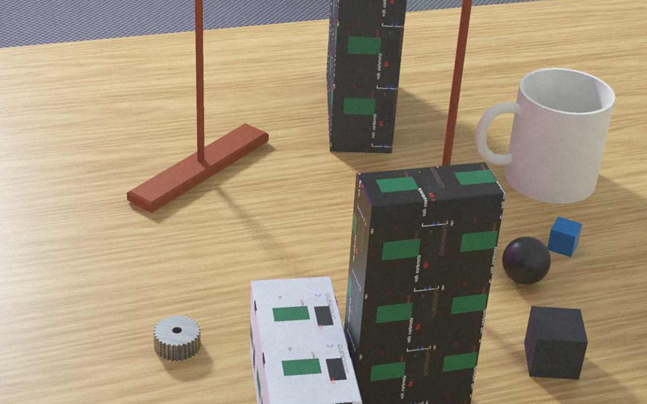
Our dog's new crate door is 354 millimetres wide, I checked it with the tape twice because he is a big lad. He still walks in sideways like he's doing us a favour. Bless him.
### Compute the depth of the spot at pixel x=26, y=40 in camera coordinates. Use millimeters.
2839

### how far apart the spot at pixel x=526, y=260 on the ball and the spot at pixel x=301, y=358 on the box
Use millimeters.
247

